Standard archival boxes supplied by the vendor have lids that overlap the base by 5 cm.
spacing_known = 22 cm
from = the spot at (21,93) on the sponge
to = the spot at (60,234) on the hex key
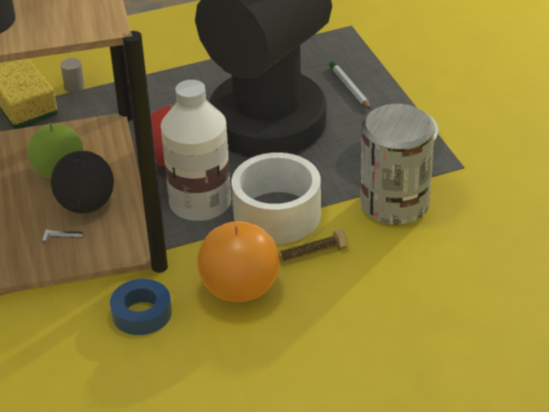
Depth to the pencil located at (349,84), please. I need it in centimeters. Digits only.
146
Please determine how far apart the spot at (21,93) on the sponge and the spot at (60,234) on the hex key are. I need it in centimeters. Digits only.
22
